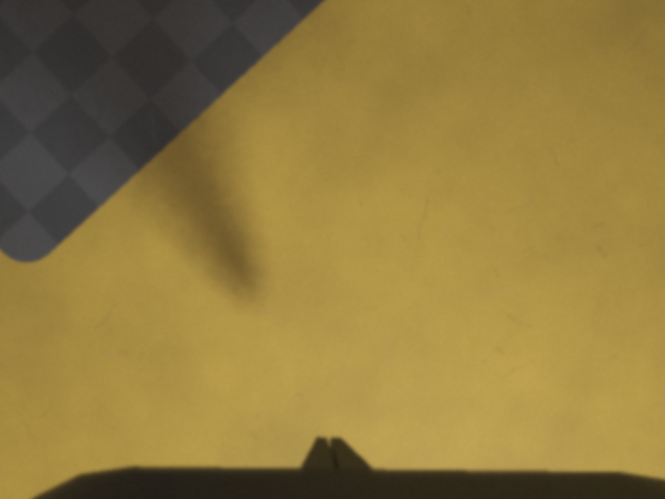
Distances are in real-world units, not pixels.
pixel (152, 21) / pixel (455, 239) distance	13.2 centimeters
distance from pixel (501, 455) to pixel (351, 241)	9.6 centimeters
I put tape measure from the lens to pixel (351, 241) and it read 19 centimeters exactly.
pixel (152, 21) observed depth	18.4 centimeters
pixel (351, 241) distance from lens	19 centimeters
